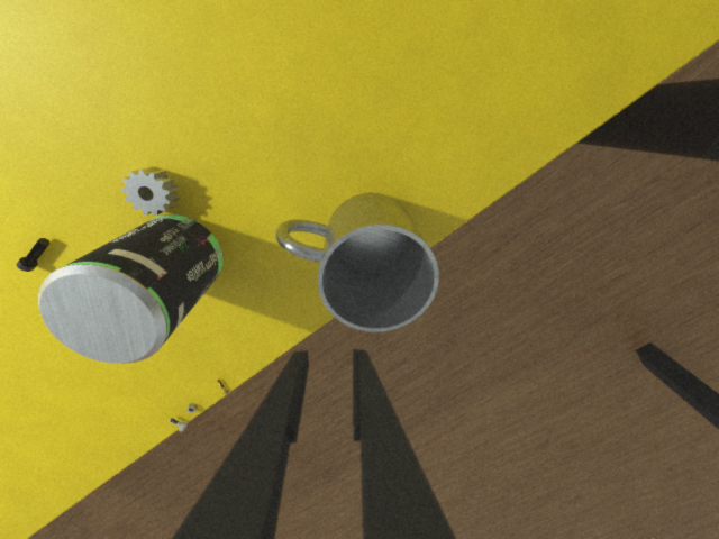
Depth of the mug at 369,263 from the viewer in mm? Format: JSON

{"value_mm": 299}

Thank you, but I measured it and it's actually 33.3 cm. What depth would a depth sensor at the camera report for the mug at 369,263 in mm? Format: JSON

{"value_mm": 333}

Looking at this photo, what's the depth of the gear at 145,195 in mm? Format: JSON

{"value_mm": 288}

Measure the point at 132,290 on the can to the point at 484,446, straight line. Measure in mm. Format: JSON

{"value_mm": 2141}

